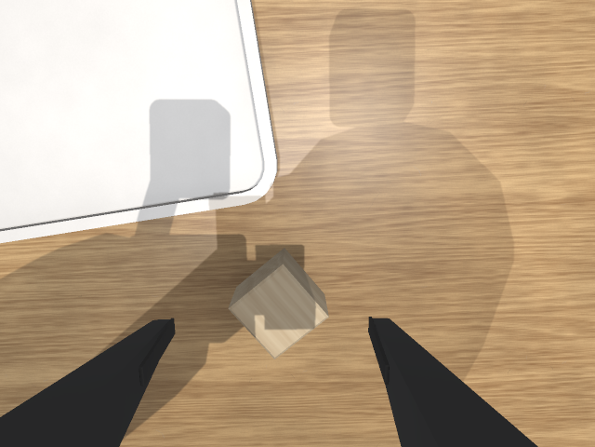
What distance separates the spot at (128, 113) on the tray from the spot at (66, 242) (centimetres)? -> I'd say 9.2 centimeters.
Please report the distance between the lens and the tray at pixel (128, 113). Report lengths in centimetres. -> 26.8 centimeters from the camera.
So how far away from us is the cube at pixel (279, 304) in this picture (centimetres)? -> Around 25.2 centimeters.
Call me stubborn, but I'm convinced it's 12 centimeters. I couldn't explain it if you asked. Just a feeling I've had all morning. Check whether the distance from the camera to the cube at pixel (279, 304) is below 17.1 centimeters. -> No
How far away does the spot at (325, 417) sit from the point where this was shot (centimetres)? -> The camera is 31 centimeters from the spot at (325, 417).
